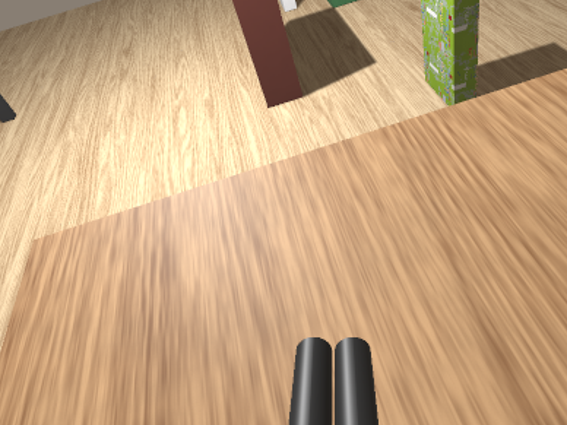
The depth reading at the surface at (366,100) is 80.2 in.
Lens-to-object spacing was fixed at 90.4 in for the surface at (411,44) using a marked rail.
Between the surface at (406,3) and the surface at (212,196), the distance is 100 in.
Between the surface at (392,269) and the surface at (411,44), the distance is 85 in.
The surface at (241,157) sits 77.4 in from the camera.
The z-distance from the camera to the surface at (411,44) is 90.4 in.
